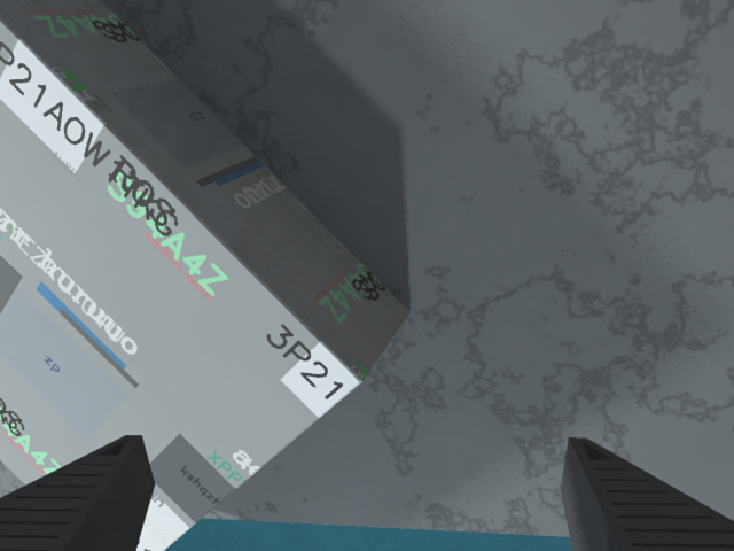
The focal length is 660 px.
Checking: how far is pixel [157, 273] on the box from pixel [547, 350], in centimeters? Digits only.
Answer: 18.4
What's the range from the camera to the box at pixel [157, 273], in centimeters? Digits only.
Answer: 29.1
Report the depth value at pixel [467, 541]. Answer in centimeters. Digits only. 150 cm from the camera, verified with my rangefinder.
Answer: 150
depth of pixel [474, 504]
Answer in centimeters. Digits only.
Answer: 35.7
